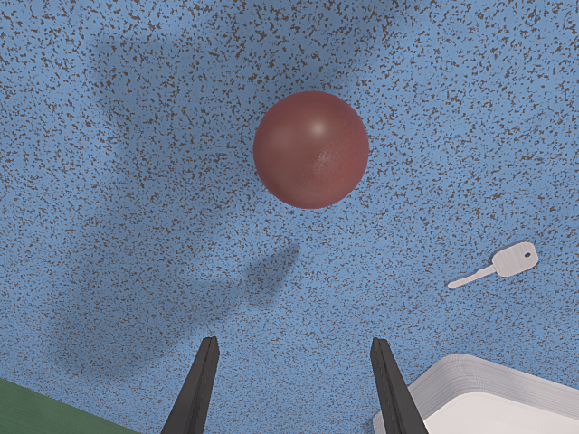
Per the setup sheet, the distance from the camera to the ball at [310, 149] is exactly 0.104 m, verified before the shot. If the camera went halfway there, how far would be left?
0.052 m
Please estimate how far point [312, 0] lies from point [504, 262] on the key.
0.164 m
